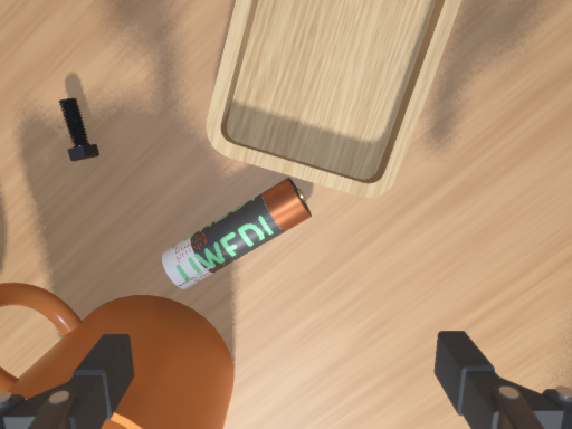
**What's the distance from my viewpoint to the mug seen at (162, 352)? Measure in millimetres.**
169 mm

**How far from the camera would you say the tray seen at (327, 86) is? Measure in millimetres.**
182 mm

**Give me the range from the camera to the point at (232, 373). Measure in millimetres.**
215 mm

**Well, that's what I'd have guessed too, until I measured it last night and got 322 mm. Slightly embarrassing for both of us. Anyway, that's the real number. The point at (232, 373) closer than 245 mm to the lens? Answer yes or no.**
no

